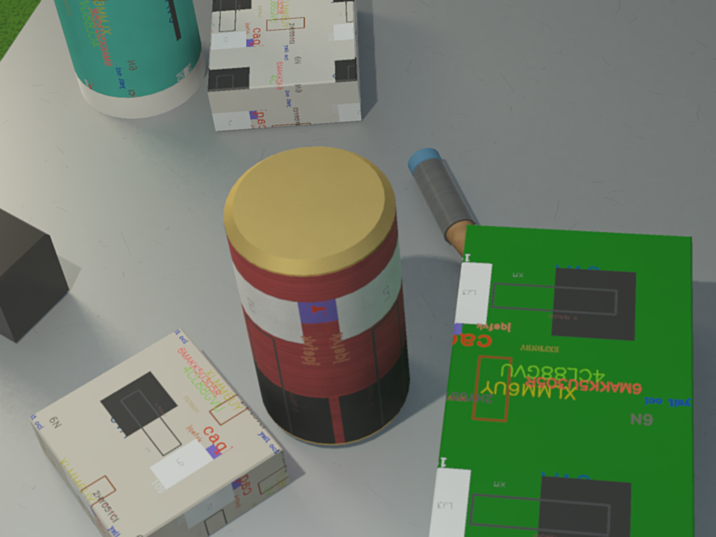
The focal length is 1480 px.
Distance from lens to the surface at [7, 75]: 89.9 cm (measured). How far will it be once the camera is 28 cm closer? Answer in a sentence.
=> That would be 61.9 cm.
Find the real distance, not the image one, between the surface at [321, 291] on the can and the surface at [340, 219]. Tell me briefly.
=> Straight line: 3.1 cm.
